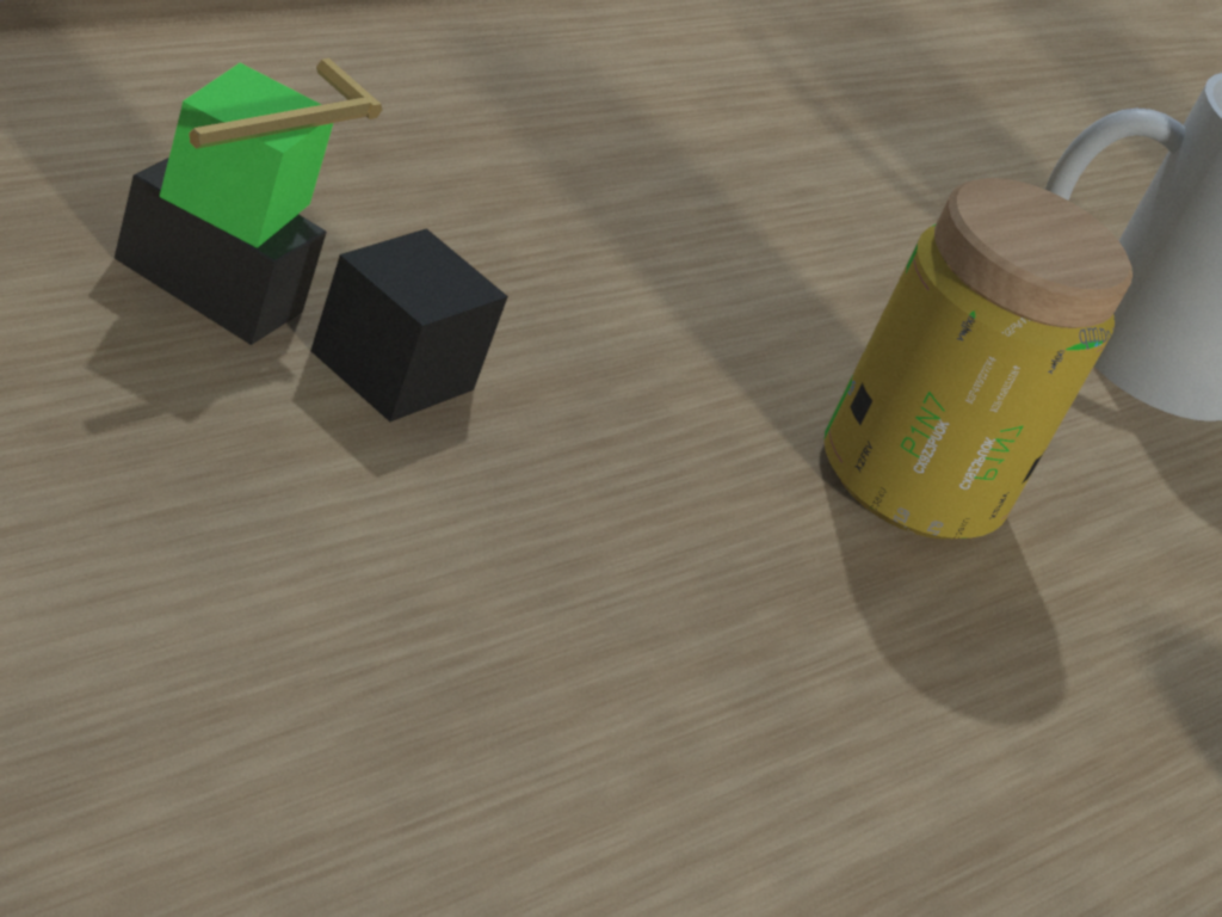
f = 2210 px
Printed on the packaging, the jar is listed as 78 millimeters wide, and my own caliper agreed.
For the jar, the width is 78 millimeters.
